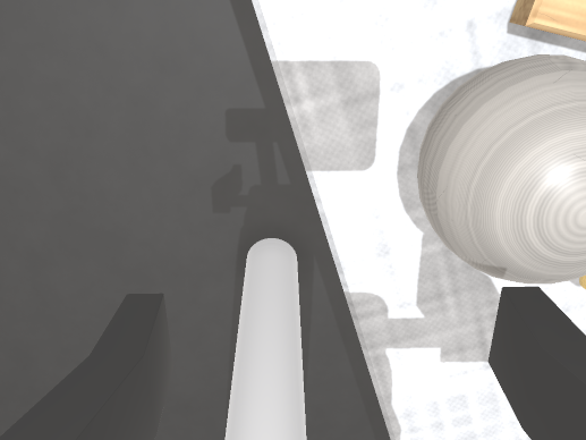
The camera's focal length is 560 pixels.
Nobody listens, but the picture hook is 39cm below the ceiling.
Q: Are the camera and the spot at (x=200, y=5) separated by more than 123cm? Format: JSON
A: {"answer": false}
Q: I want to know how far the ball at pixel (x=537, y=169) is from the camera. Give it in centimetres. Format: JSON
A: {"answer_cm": 11.5}
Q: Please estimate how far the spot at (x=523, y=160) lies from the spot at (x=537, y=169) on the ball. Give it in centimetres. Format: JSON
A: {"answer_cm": 0.3}
